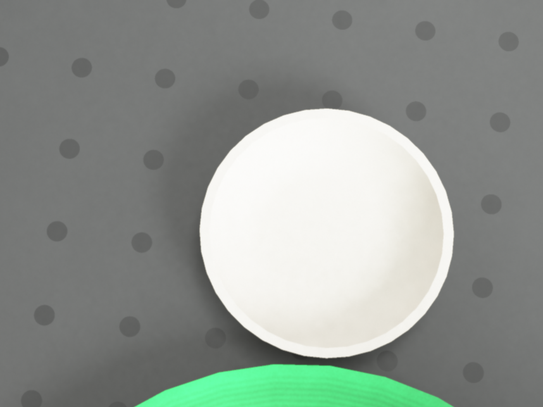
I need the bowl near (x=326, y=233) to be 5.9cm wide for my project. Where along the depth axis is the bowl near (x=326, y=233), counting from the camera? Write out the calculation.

Physical size ~ 7.8 cm
Edges: (237, 144), (415, 322)
Size in the image = sqrt((415 - 237)**2 + (322 - 144)**2) = 252 px
Focal length ~ 1590 px
Depth = focal length * physical size / size in the image = 1590 * 7.8 / 252 = 49.2 cm
